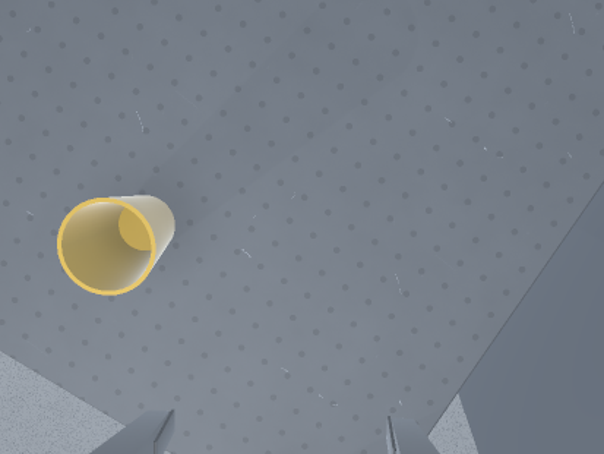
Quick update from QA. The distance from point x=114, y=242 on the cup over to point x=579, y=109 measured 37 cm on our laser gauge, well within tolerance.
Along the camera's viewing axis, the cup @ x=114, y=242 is 52 cm out.
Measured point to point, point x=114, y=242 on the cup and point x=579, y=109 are 37 cm apart.
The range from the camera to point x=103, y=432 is 155 cm.
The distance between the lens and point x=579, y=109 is 49 cm.
